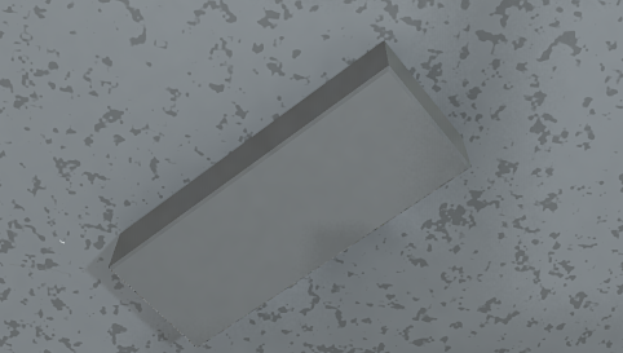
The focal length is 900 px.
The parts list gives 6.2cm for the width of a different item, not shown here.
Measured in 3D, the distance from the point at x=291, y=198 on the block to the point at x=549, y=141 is 6.3cm.
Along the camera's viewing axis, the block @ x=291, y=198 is 20cm out.
